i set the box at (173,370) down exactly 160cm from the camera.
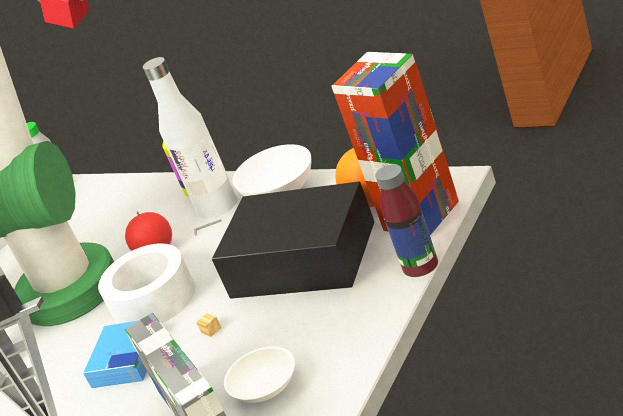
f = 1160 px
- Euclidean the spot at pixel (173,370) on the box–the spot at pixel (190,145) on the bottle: 59.1cm.
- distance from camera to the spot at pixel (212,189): 213.8cm.
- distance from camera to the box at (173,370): 160cm.
